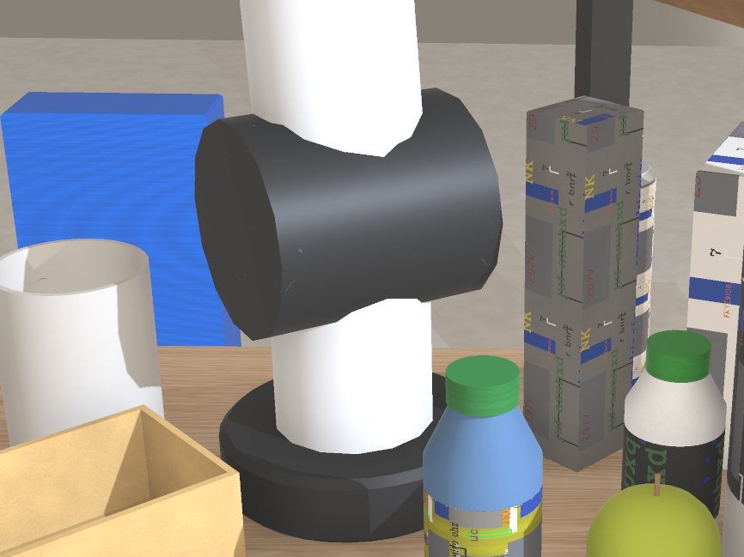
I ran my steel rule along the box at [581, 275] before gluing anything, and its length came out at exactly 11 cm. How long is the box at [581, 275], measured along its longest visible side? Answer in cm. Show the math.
True span = 11.0 cm, as given
Answer: 11.0 cm
